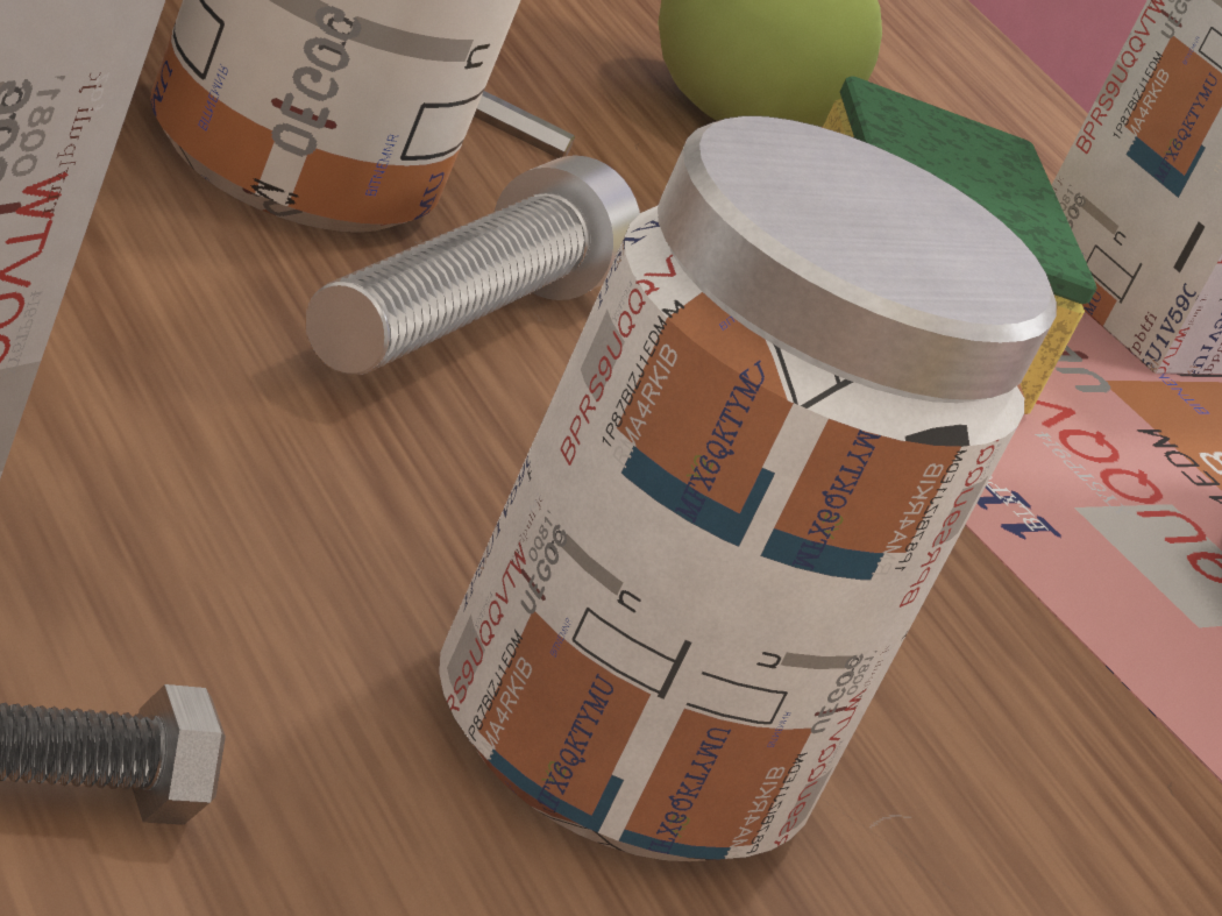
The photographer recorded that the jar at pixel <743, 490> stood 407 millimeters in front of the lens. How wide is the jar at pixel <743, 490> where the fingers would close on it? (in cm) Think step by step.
Distance = 40.7 cm (your figure)
Endpoints: (550, 401), (929, 591)
Size in the image = sqrt((929 - 550)**2 + (591 - 401)**2) = 424 px
Focal length ~ 2790 px
Physical size = distance * size in the image / focal length = 40.7 * 424 / 2790 = 6.2 cm
